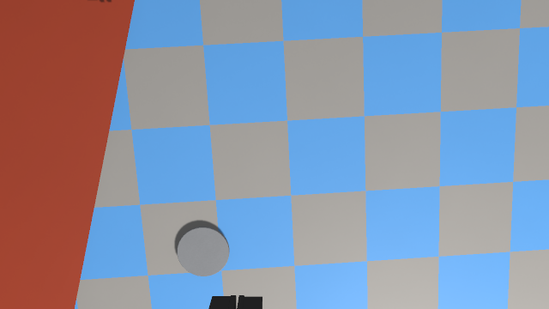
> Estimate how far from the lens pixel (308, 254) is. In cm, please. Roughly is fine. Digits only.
21
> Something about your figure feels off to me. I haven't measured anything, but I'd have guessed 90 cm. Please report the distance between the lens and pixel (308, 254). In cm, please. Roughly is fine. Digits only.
21
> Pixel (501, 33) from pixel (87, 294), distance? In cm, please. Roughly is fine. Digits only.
23
